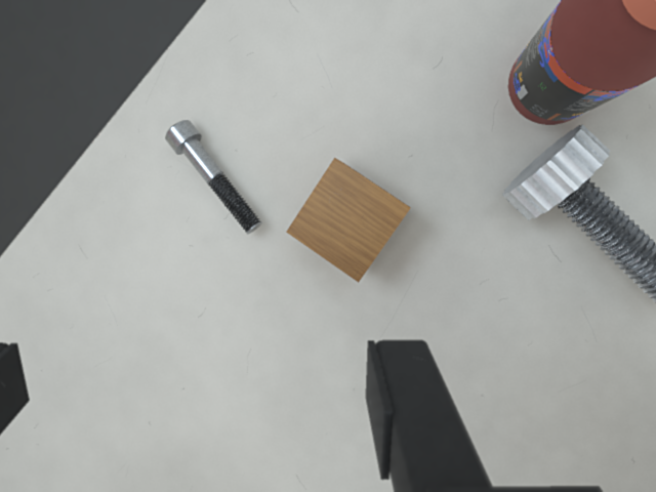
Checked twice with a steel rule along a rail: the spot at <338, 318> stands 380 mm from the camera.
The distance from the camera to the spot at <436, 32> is 352 mm.
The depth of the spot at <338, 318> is 380 mm.
